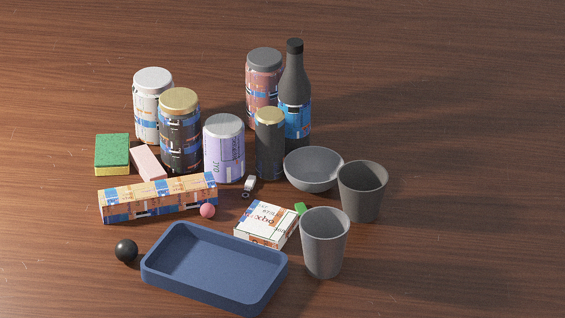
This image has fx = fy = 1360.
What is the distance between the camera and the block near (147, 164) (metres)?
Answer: approximately 2.45 m
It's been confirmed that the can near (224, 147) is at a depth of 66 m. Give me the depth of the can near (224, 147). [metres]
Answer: 66 m can't be right. It looks like about 2.4 m.
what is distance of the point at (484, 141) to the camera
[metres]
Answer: approximately 2.56 m
